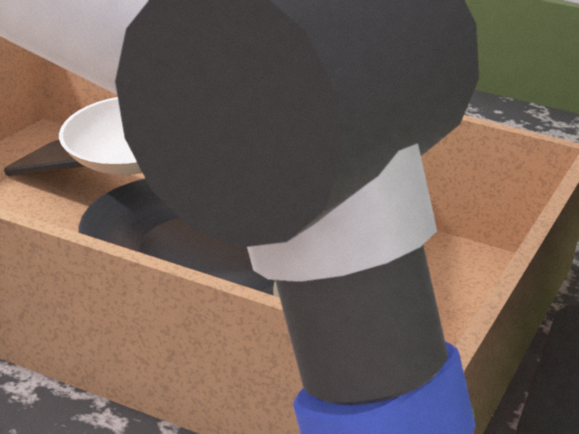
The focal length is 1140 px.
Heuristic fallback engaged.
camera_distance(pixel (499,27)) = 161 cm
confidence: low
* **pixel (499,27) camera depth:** 141.9 cm
